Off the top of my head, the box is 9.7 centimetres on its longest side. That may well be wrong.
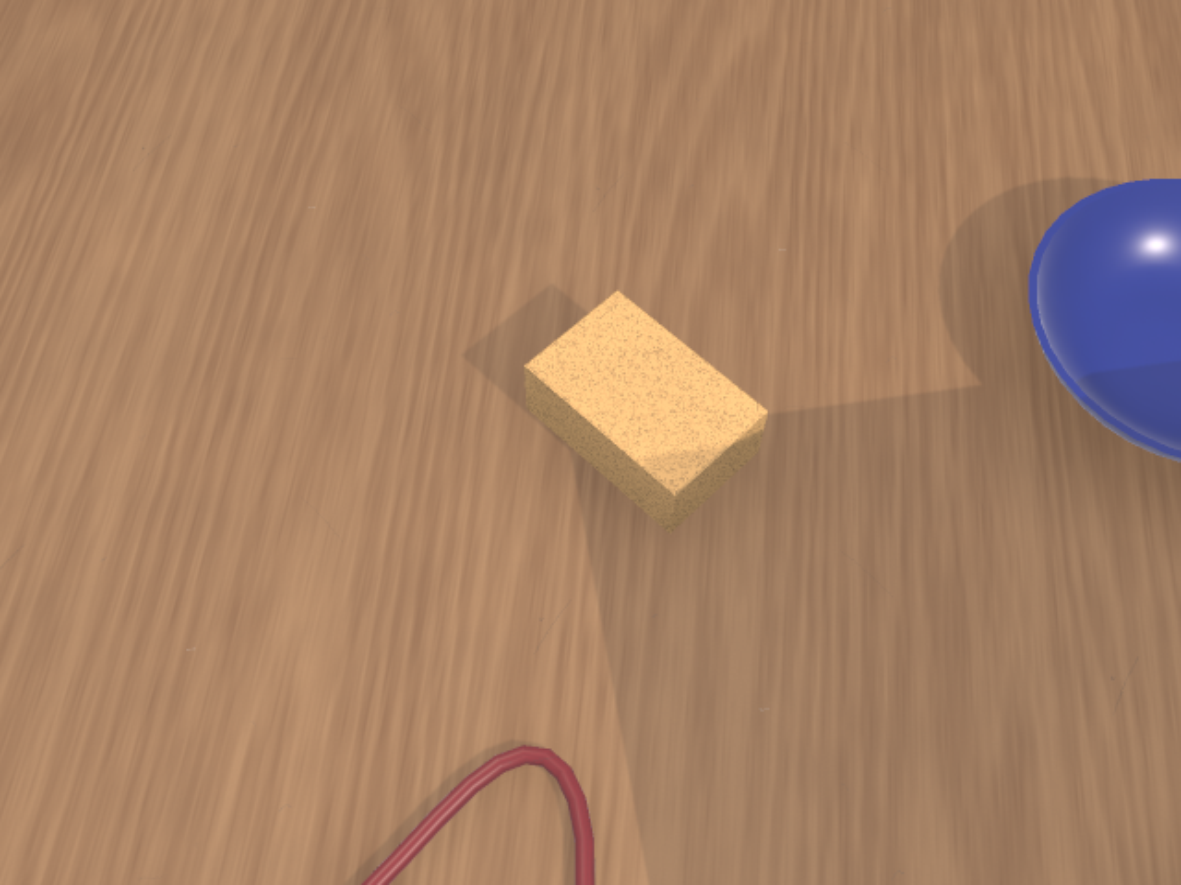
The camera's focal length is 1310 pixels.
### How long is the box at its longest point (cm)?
7.6 centimetres

